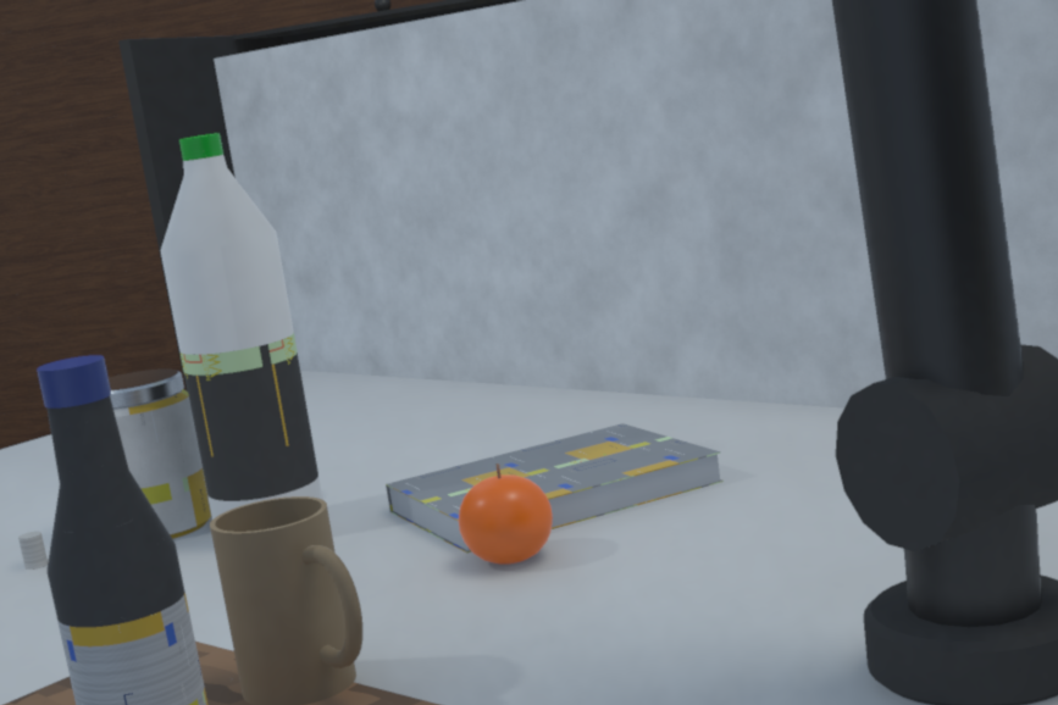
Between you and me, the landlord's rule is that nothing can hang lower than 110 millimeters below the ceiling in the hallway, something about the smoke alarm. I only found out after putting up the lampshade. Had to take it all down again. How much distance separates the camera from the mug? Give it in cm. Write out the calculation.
Real size ≈ 12.3 cm
Edges: (272, 499), (311, 703)
Size in the image = √((311 − 272)² + (703 − 499)²) = 208 px
Focal length ≈ 1570 px
Depth = focal length × real size ÷ size in the image = 1570 × 12.3 ÷ 208 = 92.8 cm
